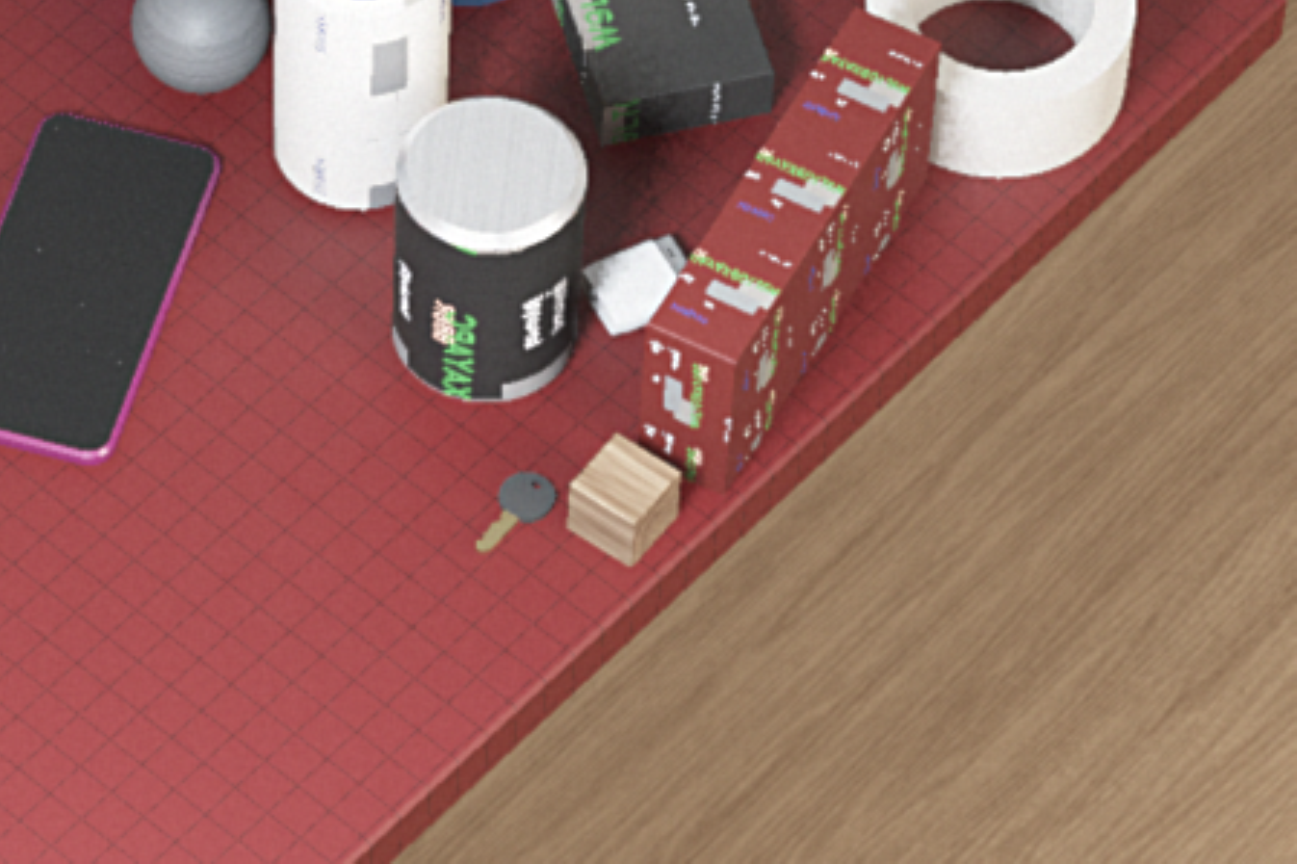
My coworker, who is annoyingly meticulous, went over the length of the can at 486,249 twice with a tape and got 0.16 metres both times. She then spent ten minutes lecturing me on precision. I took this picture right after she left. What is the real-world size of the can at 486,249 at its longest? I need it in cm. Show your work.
Actual span ≈ 16.0 cm (your figure)
So the length is 16.0 cm.
